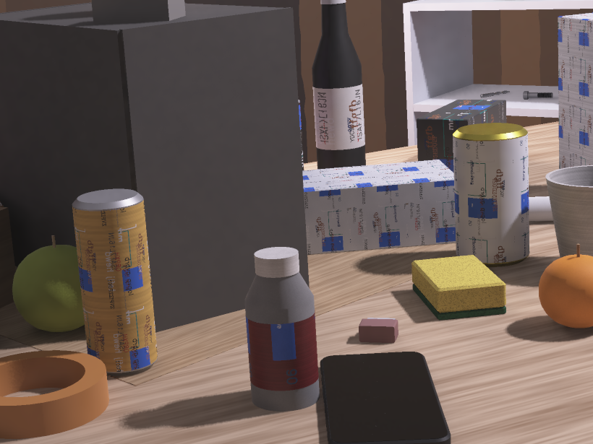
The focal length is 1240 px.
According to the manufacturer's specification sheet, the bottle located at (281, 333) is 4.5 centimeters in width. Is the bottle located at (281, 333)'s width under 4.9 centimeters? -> Yes
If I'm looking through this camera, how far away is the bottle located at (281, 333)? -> Around 79.4 centimeters
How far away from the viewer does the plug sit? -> Around 91.5 centimeters
